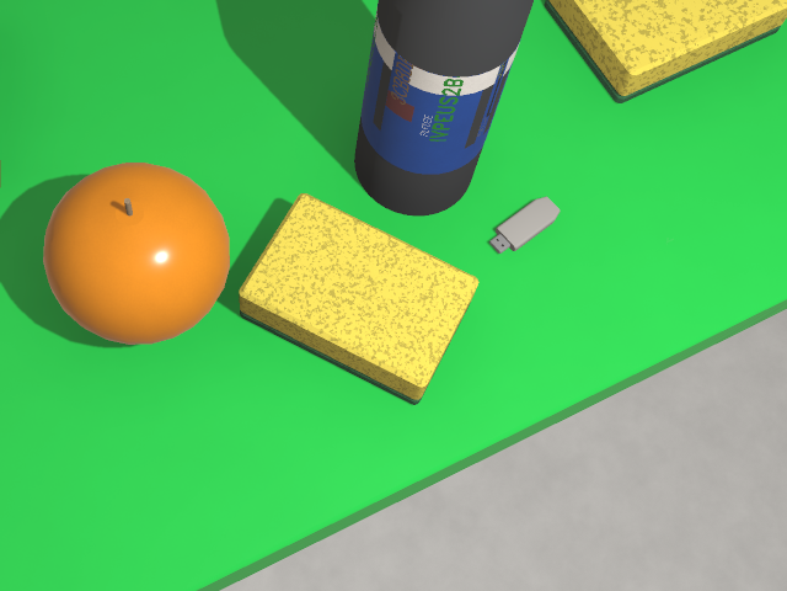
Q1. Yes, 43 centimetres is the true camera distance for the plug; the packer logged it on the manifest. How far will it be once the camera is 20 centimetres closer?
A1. Going by the figure you gave, it's 23 centimetres.

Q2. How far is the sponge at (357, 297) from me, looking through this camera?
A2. Depth: 39 centimetres.

